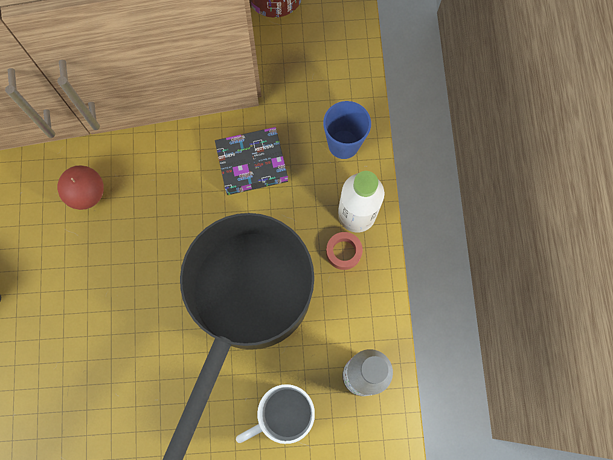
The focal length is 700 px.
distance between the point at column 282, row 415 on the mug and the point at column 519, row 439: 28.3 inches
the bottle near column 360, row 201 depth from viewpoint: 34.5 inches
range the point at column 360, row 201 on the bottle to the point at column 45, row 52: 16.2 inches
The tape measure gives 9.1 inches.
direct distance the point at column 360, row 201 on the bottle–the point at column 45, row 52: 9.1 inches
